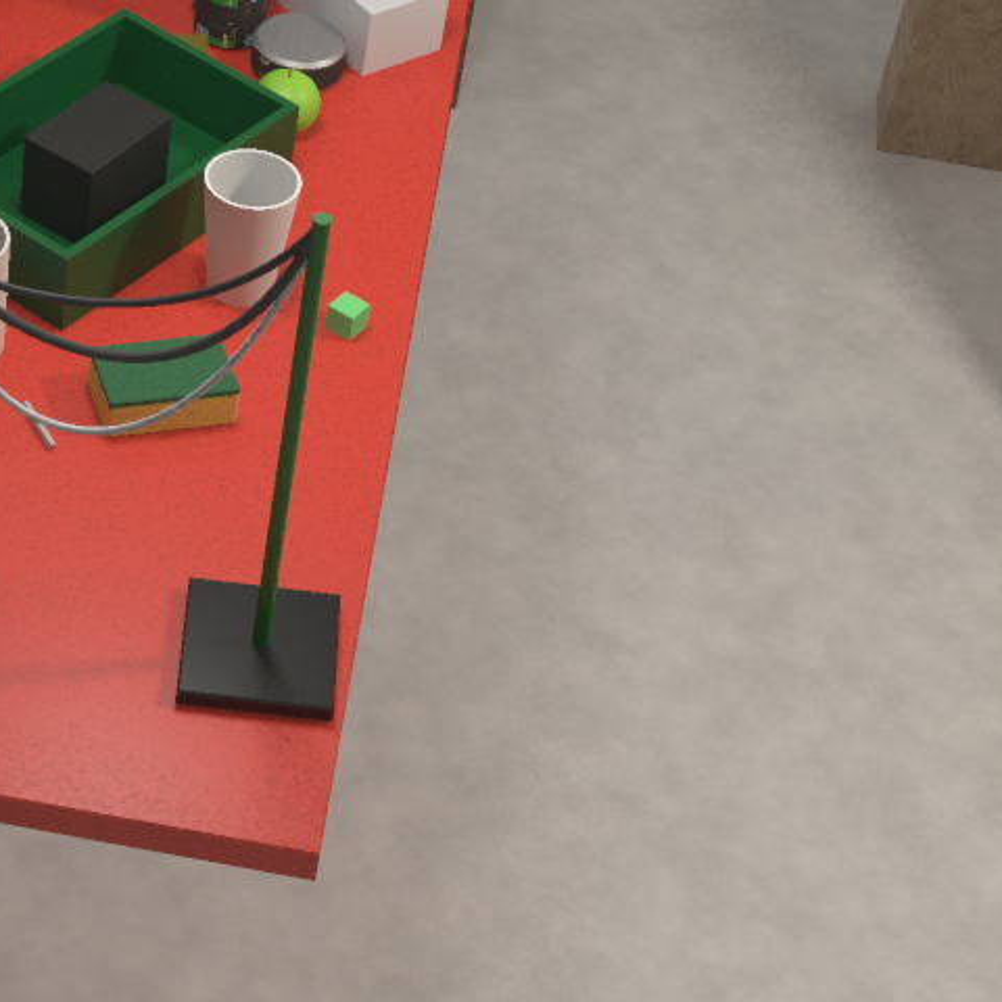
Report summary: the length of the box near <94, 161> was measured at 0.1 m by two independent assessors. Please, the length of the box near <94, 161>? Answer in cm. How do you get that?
Real size ≈ 10.0 cm (your figure)
No estimate is needed, so the answer is 10.0 cm.
